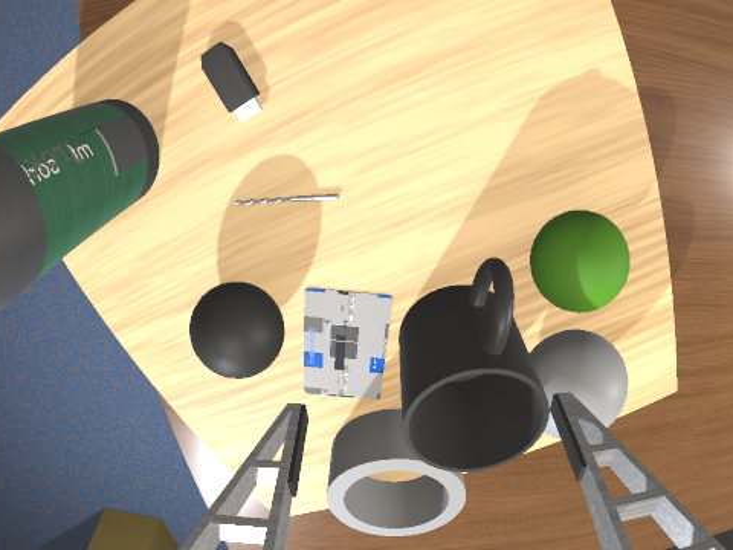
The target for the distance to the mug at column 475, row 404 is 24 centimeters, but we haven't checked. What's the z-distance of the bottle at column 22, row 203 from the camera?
Approximately 13.6 centimeters
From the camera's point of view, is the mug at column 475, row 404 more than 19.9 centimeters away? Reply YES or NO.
YES
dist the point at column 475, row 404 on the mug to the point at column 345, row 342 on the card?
Approximately 9.3 centimeters
